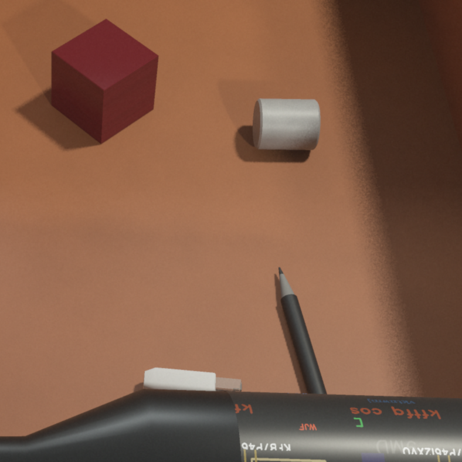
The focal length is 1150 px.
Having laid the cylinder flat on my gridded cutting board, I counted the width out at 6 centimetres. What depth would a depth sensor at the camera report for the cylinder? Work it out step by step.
Real size ≈ 6.0 cm (given)
Opposite edges: (252, 123), (319, 124)
Apparent size = sqrt((319 - 252)^2 + (124 - 123)^2) = 67 px
Depth = focal length * real size / apparent size = 1150 * 6.0 / 67 = 103.0 cm
